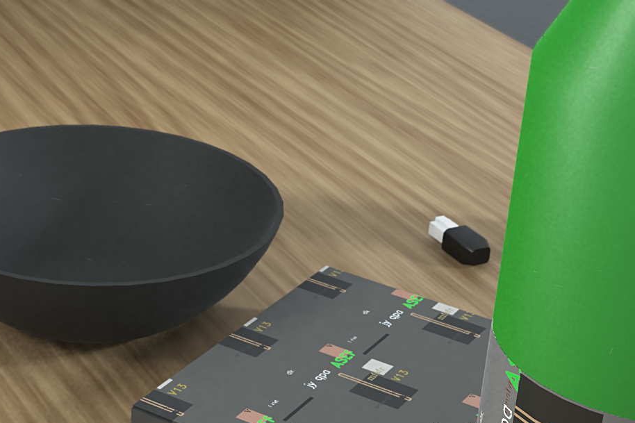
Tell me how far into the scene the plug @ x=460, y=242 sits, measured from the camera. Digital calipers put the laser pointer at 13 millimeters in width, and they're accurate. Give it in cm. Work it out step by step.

Physical size ≈ 1.8 cm
Endpoints: (449, 255), (469, 227)
Size in pixels = √((469 − 449)² + (255 − 227)²) = 34 px
Focal length ≈ 1670 px
Depth = focal length × physical size / size in pixels = 1670 × 1.8 / 34 = 88.4 cm
